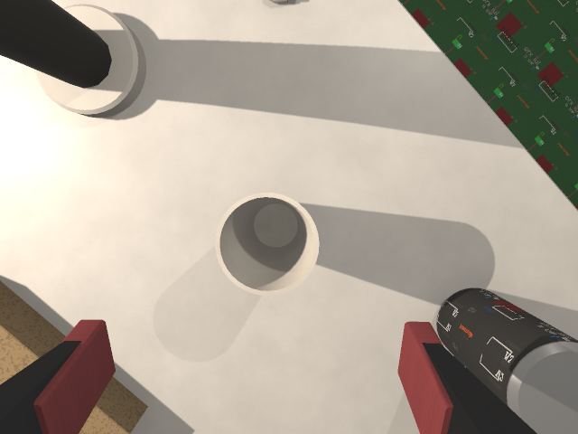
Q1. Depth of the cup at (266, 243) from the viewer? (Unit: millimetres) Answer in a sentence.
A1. In camera coordinates, the cup at (266, 243) has a depth of 334 mm.

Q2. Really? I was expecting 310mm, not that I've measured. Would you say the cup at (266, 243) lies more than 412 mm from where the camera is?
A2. No

